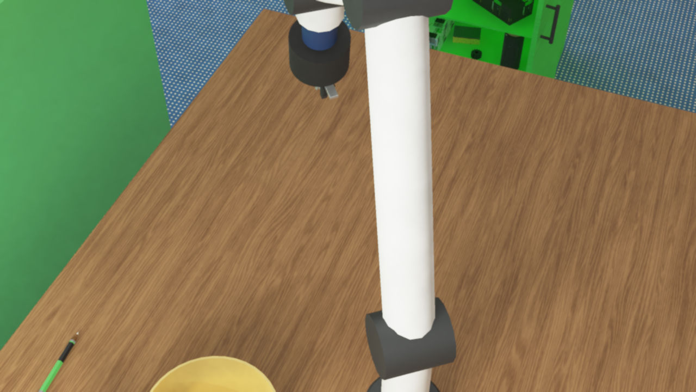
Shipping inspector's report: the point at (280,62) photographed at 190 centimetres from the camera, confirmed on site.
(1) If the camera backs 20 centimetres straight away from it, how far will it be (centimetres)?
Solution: Going by the figure you gave, it's 210 centimetres.
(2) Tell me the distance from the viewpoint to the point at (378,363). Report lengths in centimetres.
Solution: 119.2 centimetres from the camera.
